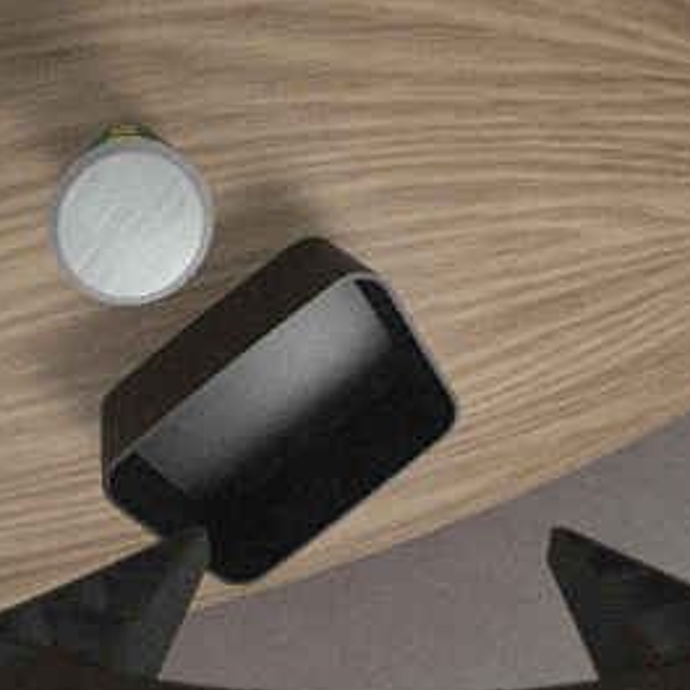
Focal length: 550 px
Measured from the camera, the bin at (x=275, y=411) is 36 cm away.
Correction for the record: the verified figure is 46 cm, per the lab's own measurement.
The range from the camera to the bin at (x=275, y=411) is 46 cm.
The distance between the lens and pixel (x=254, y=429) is 45.9 cm.
